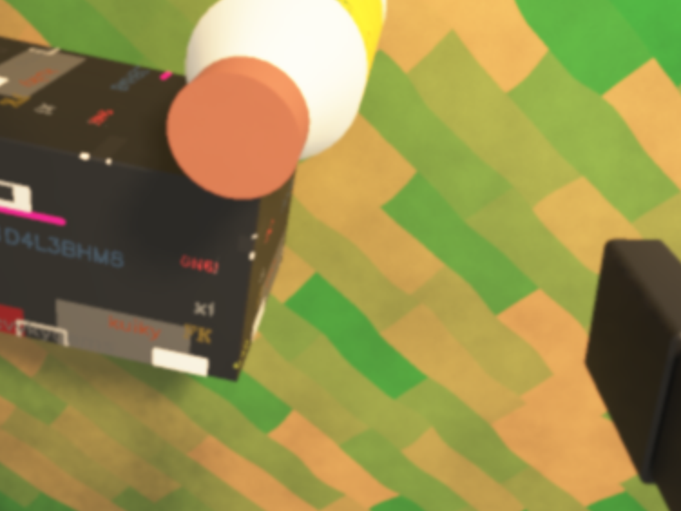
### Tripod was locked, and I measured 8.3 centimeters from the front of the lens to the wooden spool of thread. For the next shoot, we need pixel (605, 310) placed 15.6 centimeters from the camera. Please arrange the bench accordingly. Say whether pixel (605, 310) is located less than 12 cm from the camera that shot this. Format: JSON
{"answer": true}

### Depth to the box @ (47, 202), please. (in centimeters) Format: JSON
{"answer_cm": 22.6}

